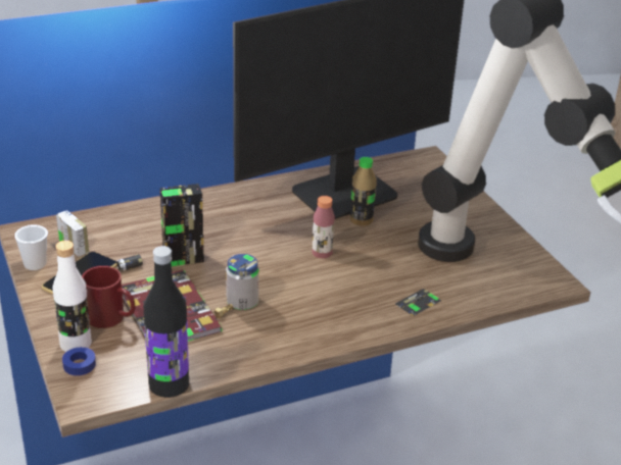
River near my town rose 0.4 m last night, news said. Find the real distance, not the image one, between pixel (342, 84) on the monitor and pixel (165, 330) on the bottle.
I get 0.8 m.

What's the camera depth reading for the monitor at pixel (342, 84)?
Close to 2.34 m.

